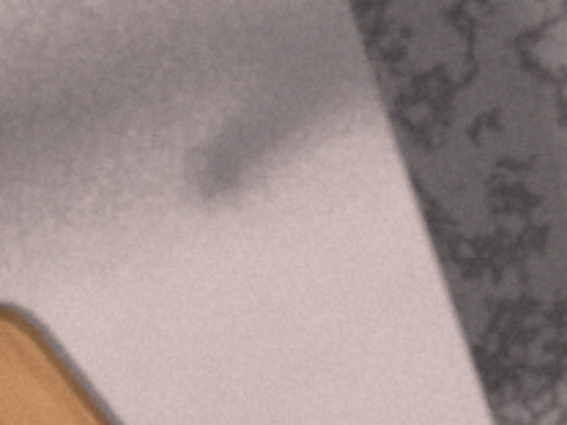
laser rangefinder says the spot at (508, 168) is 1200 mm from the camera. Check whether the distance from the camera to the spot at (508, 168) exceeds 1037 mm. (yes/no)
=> Yes
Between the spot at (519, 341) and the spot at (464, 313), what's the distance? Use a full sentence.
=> Going straight from the spot at (519, 341) to the spot at (464, 313) covers 95 mm.
